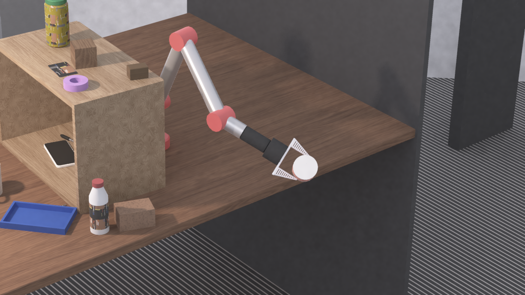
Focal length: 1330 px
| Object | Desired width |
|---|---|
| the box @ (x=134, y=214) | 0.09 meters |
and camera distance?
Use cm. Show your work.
Real span ≈ 10.8 cm
Edges: (114, 217), (154, 211)
Span in pixels = √((154 - 114)² + (217 - 211)²) = 40 px
Distance = focal length × real span / span in pixels = 1330 × 10.8 / 40 = 359.1 cm
